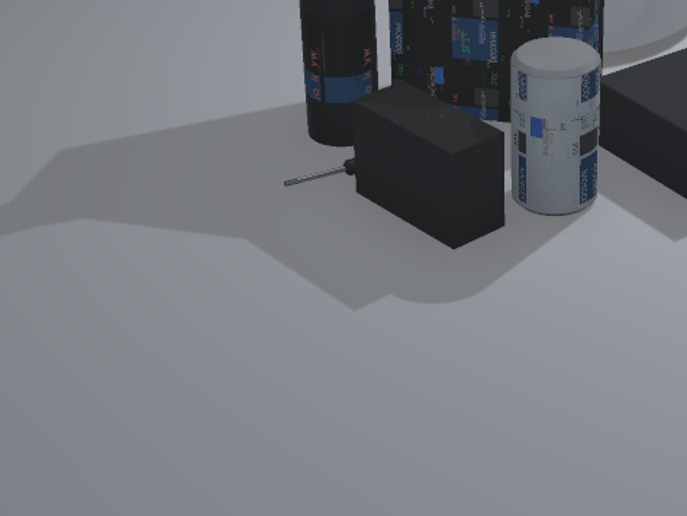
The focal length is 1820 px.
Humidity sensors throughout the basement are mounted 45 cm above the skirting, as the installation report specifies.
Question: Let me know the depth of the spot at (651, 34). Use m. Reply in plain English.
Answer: It's about 1.606 m away.

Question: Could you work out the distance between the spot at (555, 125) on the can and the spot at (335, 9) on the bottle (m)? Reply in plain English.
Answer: Estimated: 0.21 m.

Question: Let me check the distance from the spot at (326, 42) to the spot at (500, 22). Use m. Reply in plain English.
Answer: Straight line: 0.143 m.

